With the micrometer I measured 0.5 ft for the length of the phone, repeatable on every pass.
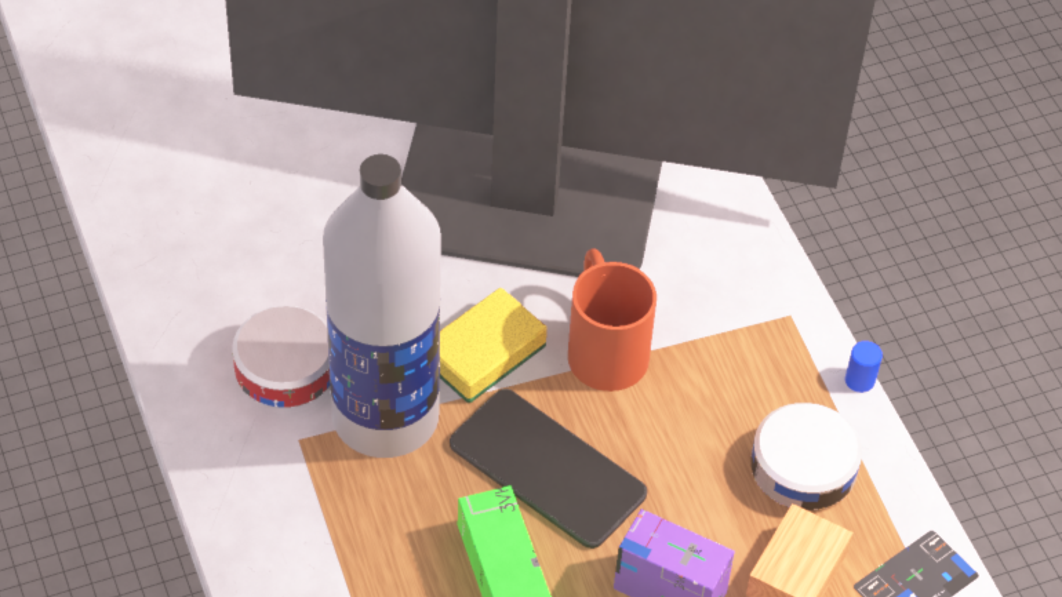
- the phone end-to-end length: 0.5 ft.
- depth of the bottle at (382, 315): 6.2 ft.
